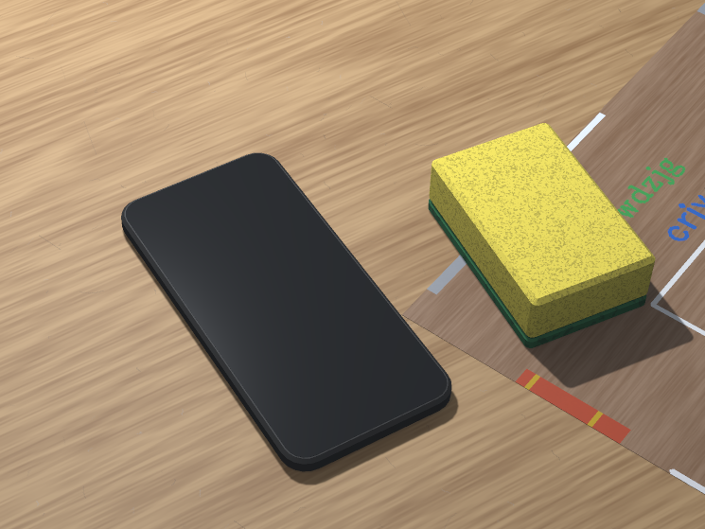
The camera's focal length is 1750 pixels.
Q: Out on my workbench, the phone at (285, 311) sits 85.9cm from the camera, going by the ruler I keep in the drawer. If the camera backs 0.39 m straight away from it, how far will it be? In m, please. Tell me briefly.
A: It works out to 1.249 m.
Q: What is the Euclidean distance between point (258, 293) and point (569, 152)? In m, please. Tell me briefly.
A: The distance from point (258, 293) to point (569, 152) is 0.176 m.
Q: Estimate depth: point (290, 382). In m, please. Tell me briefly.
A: Point (290, 382) has a depth from the camera of 0.83 m.
